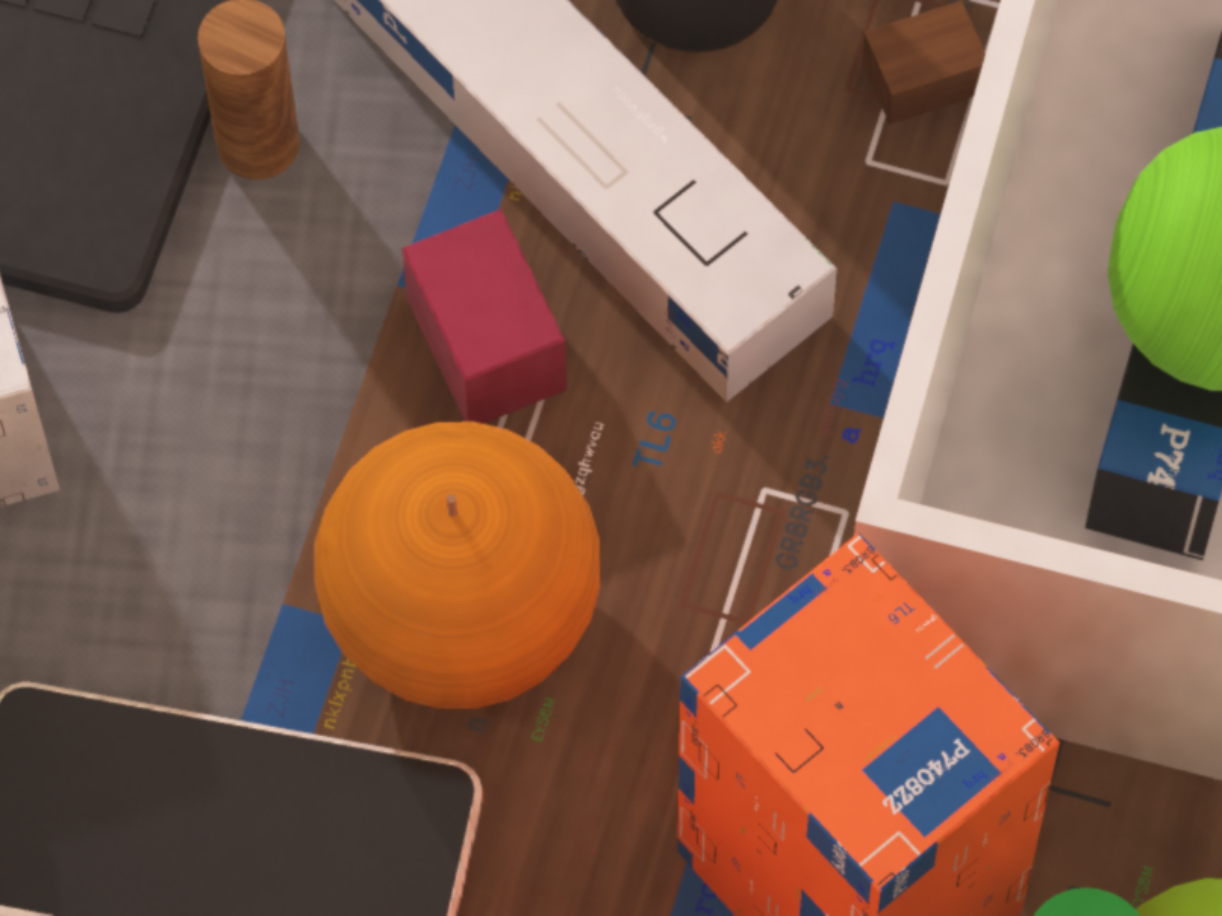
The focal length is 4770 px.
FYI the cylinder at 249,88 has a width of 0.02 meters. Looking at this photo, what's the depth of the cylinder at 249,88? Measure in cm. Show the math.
Actual size ~ 2.0 cm (your figure)
Endpoints: (208, 95), (291, 83)
Apparent size = sqrt((291 - 208)**2 + (95 - 83)**2) = 84 px
Depth = focal length * actual size / apparent size = 4770 * 2.0 / 84 = 113.6 cm
